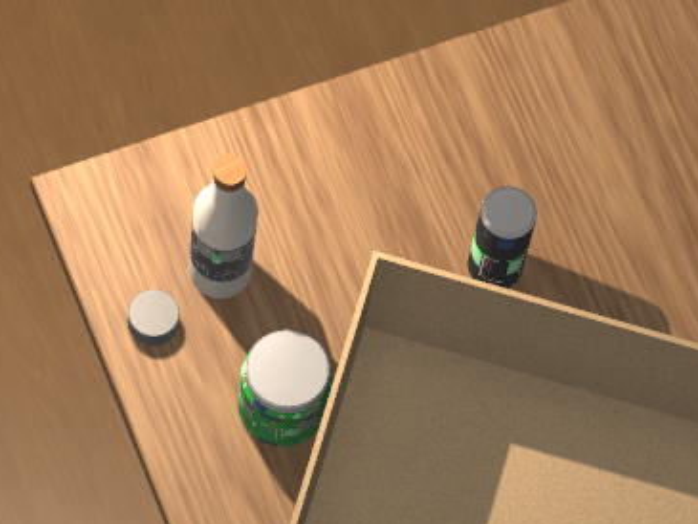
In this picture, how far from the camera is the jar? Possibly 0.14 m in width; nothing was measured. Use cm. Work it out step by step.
True size ≈ 8.1 cm
Endpoints: (241, 377), (327, 399)
Size in pixels = √((327 − 241)² + (399 − 377)²) = 89 px
Focal length ≈ 4210 px
Depth = focal length × true size ÷ size in pixels = 4210 × 8.1 ÷ 89 = 383.2 cm
